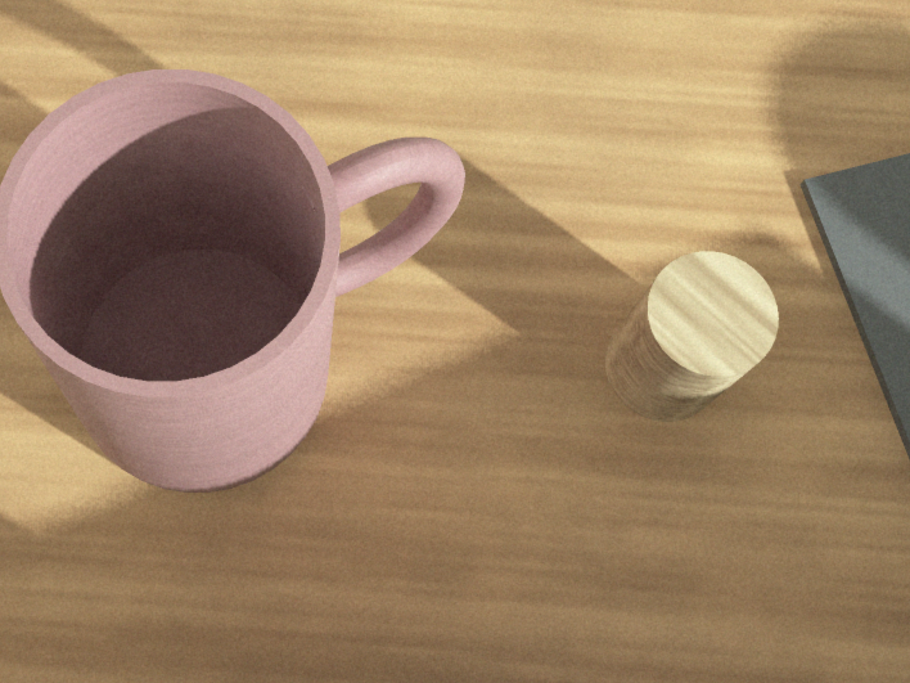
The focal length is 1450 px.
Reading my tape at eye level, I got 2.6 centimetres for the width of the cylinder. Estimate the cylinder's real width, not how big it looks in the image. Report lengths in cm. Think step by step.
Physical size: about 2.6 cm (as stated)
So the width is 2.6 cm.
